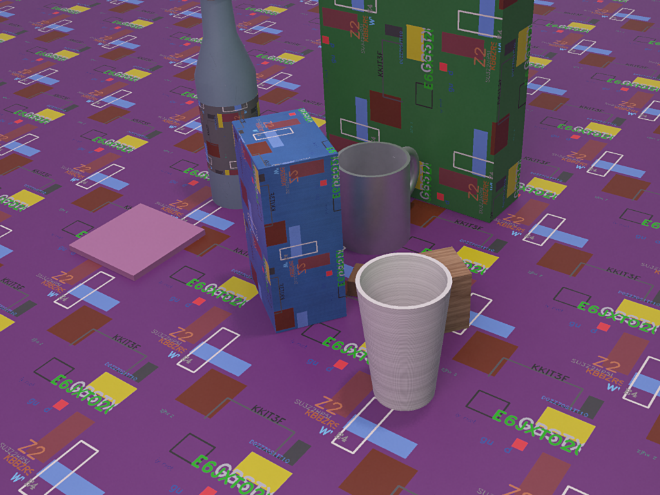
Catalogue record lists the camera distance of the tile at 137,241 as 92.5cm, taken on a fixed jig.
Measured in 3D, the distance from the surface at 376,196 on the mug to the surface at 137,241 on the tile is 26.7cm.
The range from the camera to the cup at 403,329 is 64.3cm.
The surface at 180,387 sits 74cm from the camera.
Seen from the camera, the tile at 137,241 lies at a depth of 92.5cm.
